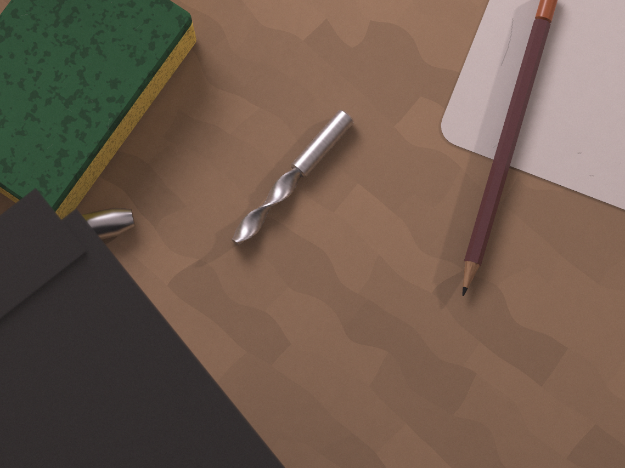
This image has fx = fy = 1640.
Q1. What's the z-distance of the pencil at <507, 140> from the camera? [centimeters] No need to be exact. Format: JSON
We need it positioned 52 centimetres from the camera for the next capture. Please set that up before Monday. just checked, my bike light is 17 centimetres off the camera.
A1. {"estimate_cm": 67}

